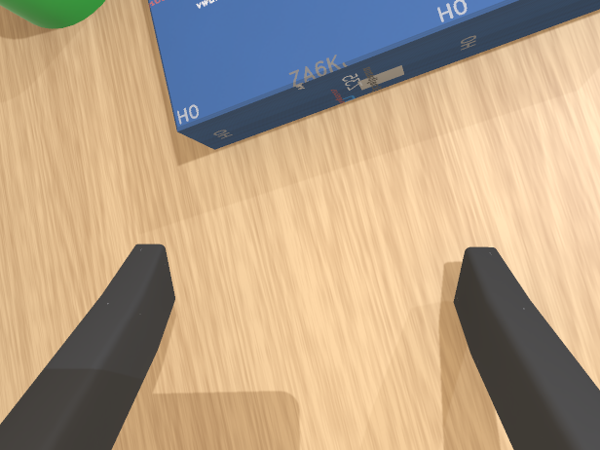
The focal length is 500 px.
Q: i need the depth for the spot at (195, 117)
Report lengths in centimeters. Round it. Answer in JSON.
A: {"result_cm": 13}
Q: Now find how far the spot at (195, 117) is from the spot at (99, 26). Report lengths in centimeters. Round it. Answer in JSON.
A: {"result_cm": 7}
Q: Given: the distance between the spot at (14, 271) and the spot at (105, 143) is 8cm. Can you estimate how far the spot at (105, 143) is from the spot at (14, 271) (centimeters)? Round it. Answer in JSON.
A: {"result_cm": 8}
